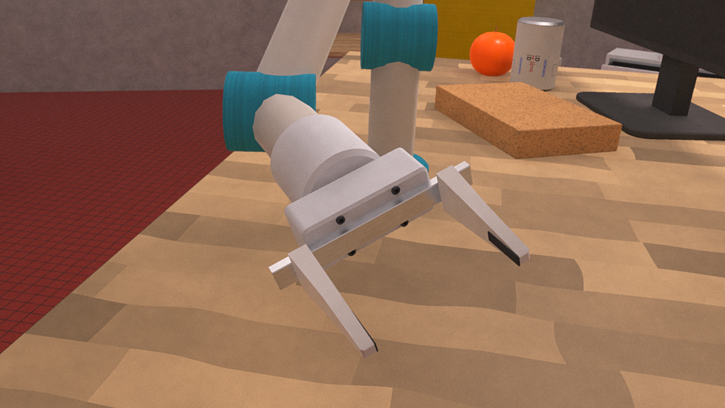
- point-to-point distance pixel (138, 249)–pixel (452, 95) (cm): 50.4
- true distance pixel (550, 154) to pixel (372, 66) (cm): 29
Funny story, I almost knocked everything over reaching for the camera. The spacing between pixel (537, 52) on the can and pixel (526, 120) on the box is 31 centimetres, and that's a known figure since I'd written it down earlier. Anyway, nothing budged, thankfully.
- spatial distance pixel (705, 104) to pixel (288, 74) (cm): 82
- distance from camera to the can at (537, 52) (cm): 101.3
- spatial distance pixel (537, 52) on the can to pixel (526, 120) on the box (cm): 31
